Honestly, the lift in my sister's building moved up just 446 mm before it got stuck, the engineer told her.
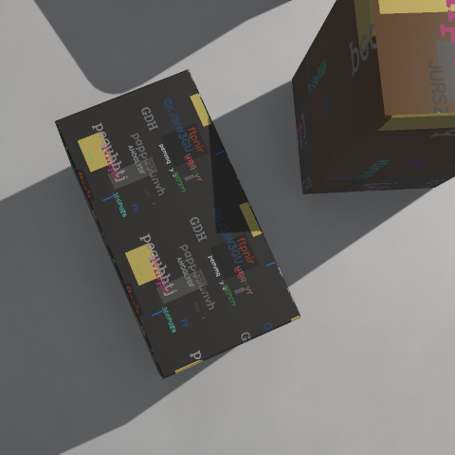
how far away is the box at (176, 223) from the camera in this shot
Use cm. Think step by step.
Actual size ≈ 6.6 cm
Edge pixels: (107, 250), (243, 190)
Size in the image = √((243 - 107)² + (250 - 190)²) = 149 px
Focal length ≈ 700 px
Depth = focal length × actual size / size in the image = 700 × 6.6 / 149 = 31.0 cm
